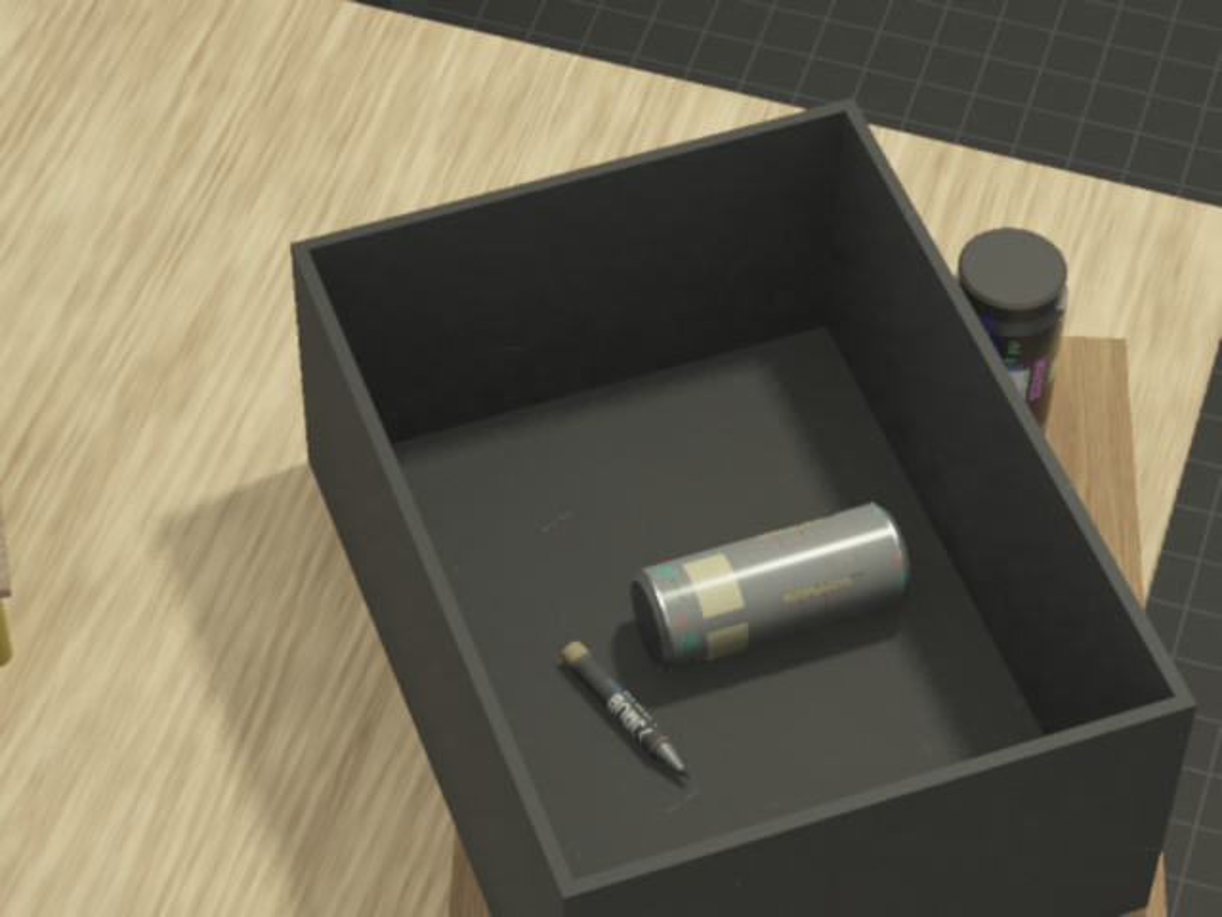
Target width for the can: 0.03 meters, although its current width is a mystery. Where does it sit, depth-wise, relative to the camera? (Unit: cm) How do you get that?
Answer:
Actual span ≈ 5.2 cm
Edge pixels: (757, 538), (785, 637)
Span in pixels = √((785 − 757)² + (637 − 538)²) = 103 px
Focal length ≈ 3620 px
Distance = focal length × actual span ÷ span in pixels = 3620 × 5.2 ÷ 103 = 182.8 cm
